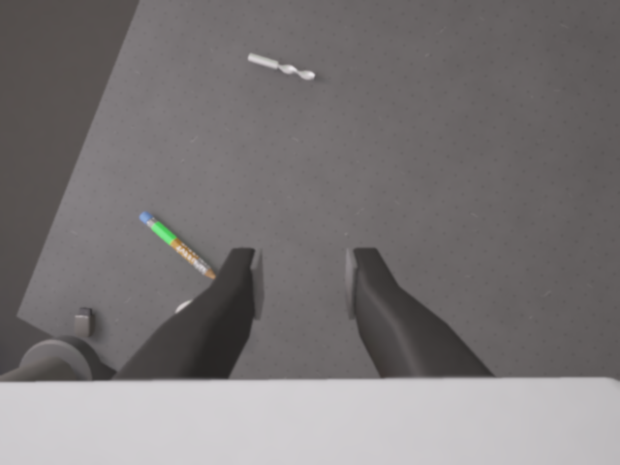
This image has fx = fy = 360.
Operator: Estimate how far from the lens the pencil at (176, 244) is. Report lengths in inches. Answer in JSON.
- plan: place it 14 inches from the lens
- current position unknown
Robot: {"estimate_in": 14.5}
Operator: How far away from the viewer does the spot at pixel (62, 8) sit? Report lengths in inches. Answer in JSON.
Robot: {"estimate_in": 50.9}
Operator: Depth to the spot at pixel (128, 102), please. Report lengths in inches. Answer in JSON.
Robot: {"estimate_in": 15.1}
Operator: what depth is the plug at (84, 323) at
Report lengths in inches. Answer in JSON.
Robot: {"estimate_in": 15.1}
